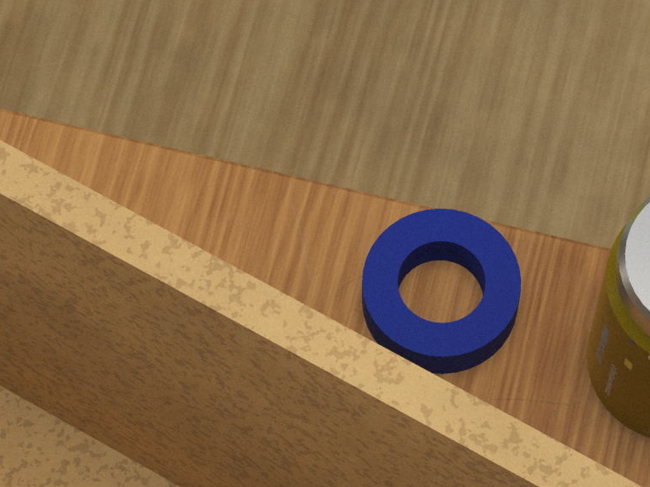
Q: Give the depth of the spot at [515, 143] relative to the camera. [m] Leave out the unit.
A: 1.756
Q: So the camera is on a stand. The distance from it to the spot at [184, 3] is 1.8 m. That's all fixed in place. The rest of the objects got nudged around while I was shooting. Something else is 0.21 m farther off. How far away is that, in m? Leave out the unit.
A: 2.01
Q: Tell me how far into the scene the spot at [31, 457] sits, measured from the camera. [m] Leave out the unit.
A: 0.928
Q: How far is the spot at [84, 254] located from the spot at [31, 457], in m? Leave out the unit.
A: 0.208
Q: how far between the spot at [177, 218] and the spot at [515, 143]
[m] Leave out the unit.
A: 0.814
